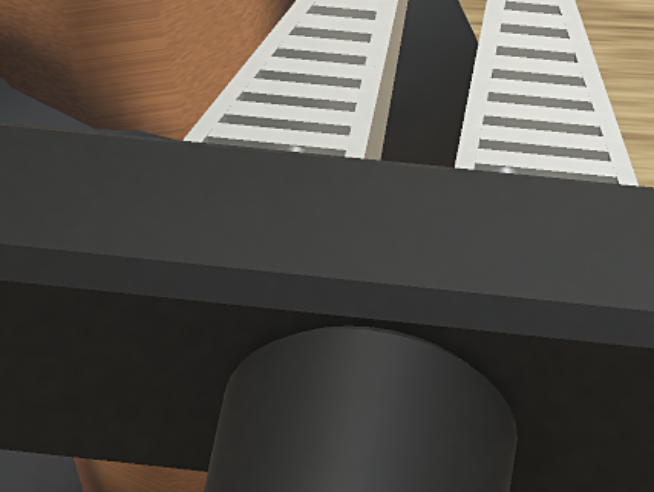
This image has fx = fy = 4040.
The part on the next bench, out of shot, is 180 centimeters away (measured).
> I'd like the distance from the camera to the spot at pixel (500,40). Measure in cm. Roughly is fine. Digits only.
68
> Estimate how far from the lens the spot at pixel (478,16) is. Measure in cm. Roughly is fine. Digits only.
108
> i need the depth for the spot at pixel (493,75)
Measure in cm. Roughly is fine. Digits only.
68
